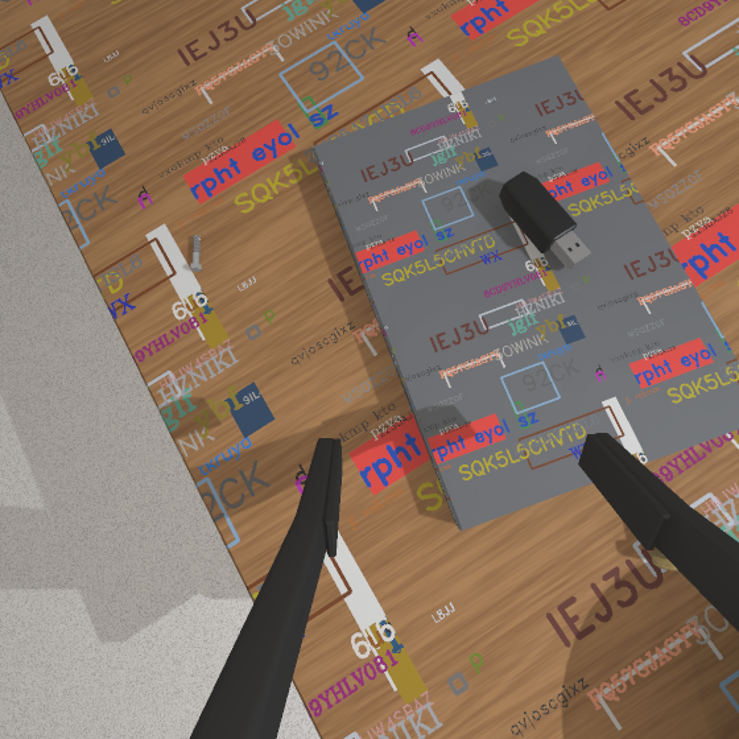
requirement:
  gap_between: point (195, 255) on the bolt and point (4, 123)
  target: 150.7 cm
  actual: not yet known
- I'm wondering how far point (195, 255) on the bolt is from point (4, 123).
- About 143.7 cm.
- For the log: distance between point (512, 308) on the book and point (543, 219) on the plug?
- Somewhere around 3.6 cm.
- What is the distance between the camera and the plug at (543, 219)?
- It's about 14.3 cm away.
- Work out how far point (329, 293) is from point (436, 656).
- It's about 15.5 cm.
